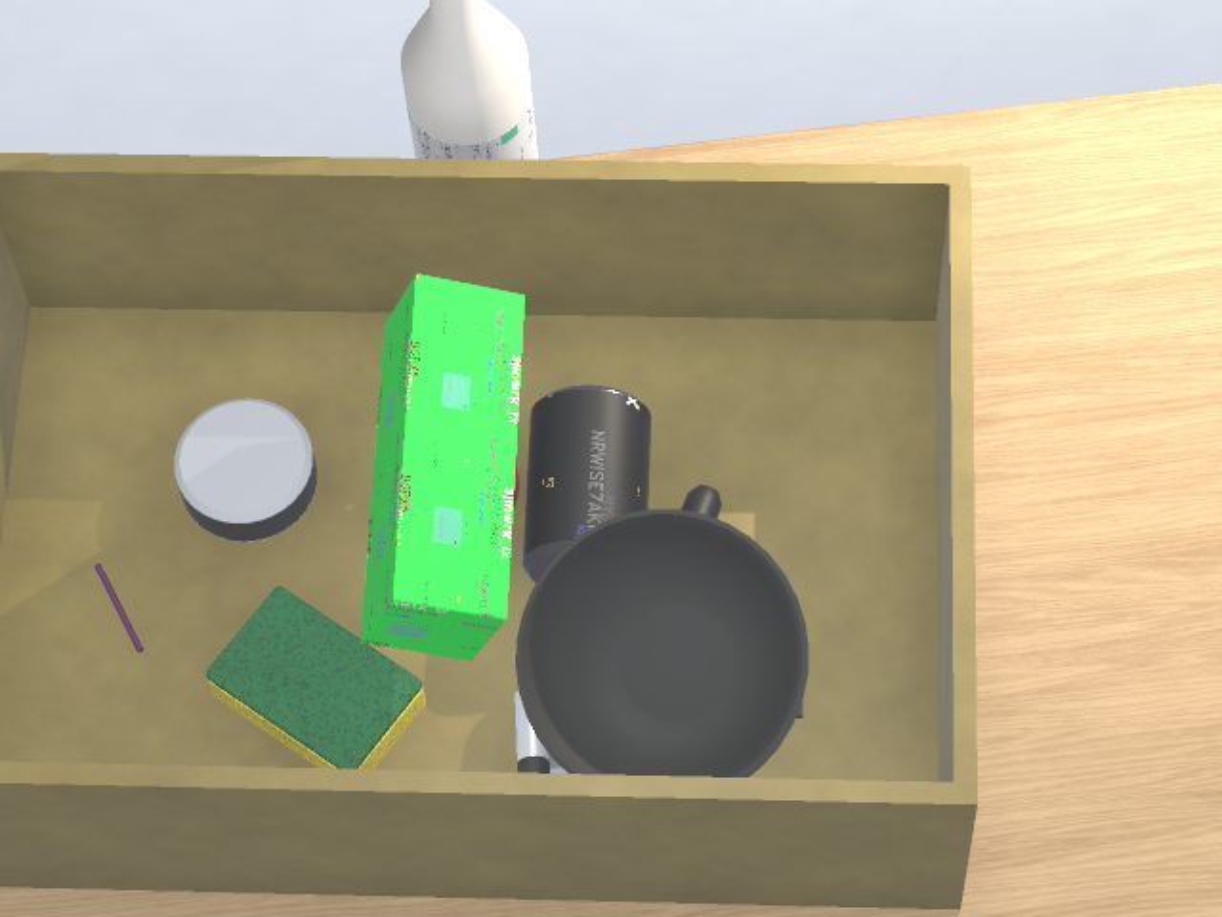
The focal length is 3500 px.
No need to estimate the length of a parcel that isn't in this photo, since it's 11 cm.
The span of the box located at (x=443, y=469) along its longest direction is 22 cm.
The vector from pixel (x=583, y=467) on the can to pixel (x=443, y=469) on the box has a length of 12 cm.
